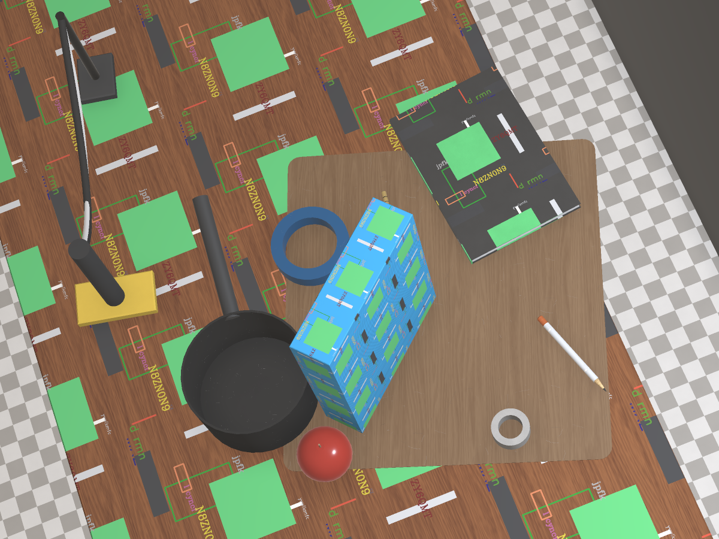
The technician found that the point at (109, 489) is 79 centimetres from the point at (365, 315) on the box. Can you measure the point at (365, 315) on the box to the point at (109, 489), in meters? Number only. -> 0.79
